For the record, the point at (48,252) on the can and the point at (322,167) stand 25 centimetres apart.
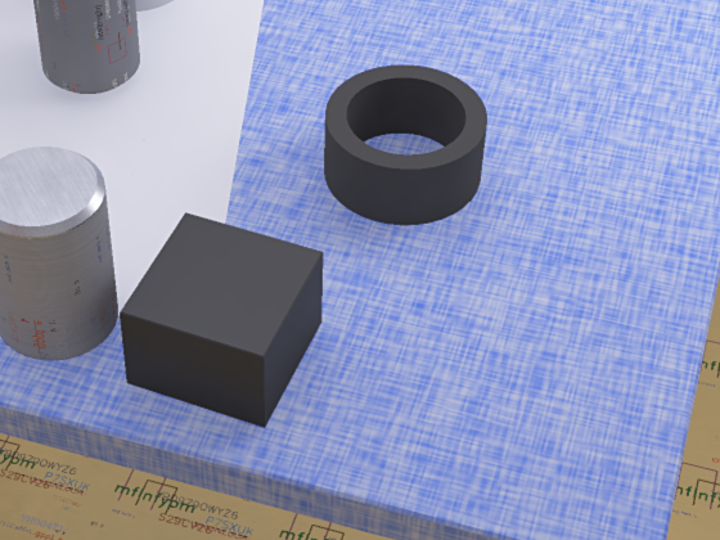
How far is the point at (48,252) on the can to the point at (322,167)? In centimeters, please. 25 cm.
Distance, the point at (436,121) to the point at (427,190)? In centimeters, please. 8.1 cm.
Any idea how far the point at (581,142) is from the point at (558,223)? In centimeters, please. 8.2 cm.
